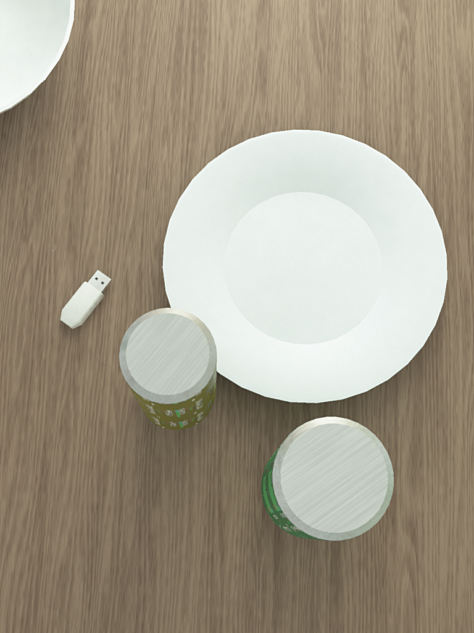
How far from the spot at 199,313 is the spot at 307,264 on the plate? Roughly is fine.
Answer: ~9 centimeters.
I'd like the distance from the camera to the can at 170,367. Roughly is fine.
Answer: ~47 centimeters.
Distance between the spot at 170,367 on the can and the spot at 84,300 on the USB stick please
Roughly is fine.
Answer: ~16 centimeters.
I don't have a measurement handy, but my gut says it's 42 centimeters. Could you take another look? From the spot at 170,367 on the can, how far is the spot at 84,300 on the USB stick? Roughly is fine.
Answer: ~16 centimeters.
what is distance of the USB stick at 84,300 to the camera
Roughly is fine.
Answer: ~61 centimeters.
